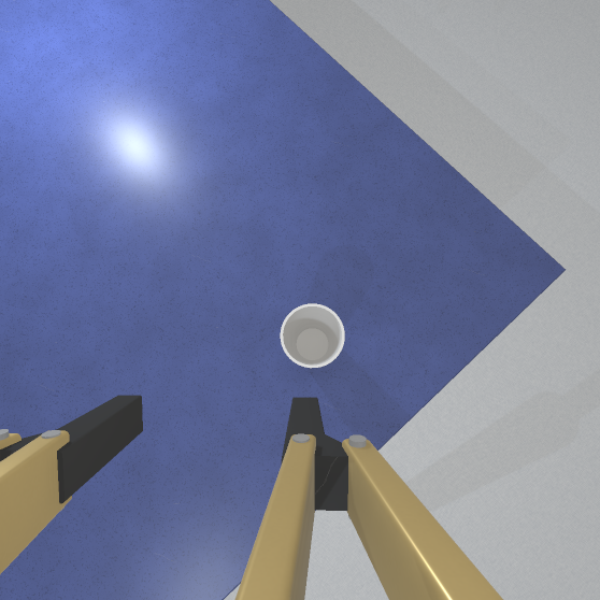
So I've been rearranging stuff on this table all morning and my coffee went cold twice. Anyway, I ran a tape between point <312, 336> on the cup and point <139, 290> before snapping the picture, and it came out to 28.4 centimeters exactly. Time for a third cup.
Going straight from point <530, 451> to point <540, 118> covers 128.2 centimeters.
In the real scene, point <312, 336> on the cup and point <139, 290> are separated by 28.4 centimeters, point to point.
